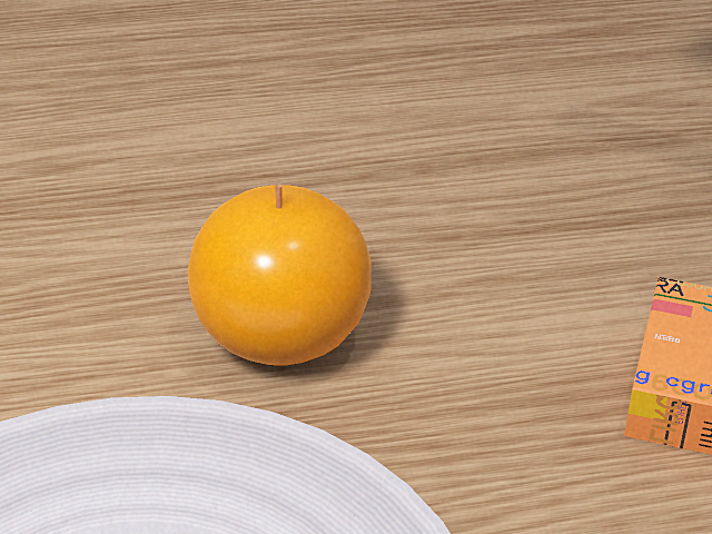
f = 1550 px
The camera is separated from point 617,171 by 75.4 cm.
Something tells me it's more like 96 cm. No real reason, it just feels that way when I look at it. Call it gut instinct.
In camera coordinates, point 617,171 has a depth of 75.4 cm.
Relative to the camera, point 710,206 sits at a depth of 73.3 cm.
